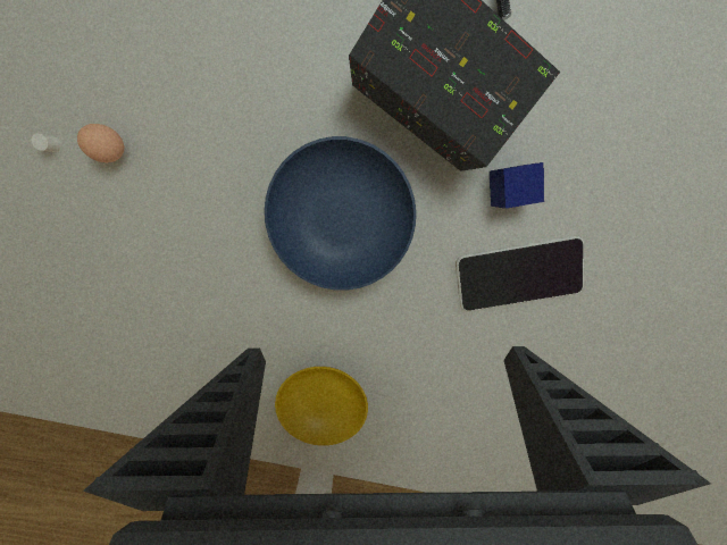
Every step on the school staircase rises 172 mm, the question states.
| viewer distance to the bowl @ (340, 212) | 378 mm. |
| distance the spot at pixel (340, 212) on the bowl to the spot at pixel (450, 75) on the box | 179 mm. |
